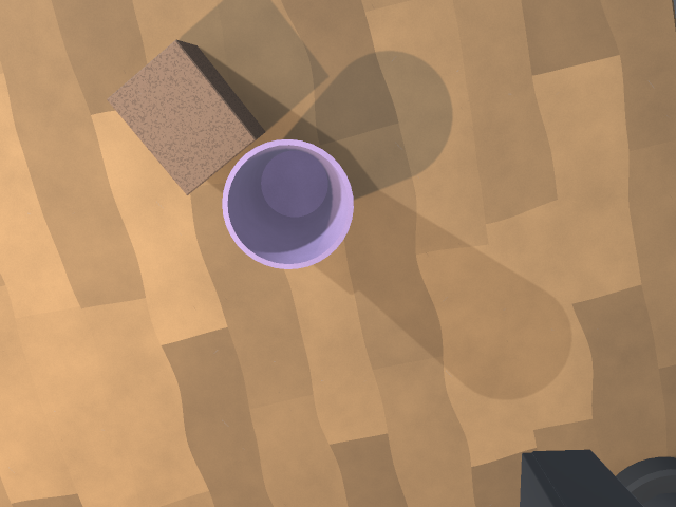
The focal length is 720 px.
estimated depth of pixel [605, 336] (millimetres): 508
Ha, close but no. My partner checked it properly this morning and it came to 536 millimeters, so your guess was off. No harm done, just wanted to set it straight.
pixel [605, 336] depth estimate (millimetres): 536
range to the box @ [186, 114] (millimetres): 423
